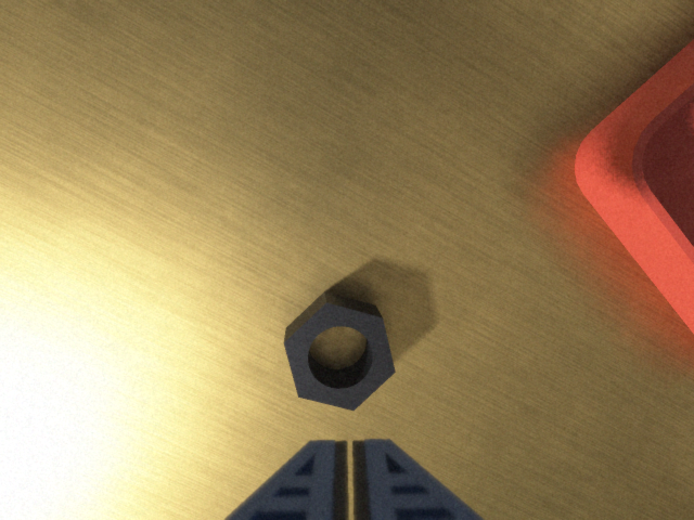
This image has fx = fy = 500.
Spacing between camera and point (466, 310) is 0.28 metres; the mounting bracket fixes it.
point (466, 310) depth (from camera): 0.28 metres
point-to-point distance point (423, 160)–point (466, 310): 0.086 metres
